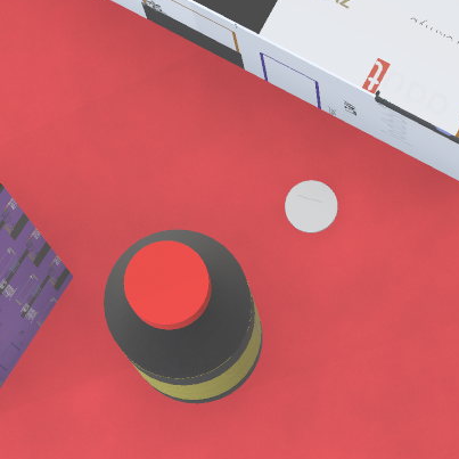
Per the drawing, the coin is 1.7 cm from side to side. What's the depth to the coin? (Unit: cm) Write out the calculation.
Actual span ≈ 1.7 cm (from the question)
Edges: (292, 224), (329, 188)
Span in the image = √((329 − 292)² + (224 − 188)²) = 52 px
Focal length ≈ 2520 px
Depth = focal length × actual span ÷ span in the image = 2520 × 1.7 ÷ 52 = 82.4 cm
